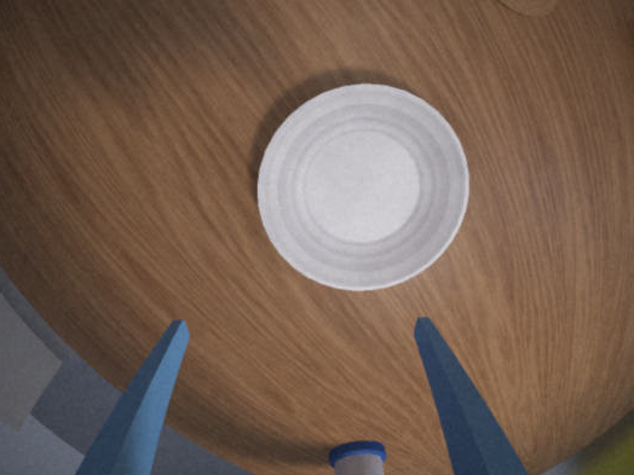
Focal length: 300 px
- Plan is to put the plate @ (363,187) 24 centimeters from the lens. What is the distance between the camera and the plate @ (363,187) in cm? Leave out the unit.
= 21.1
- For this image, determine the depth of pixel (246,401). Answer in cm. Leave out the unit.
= 31.9
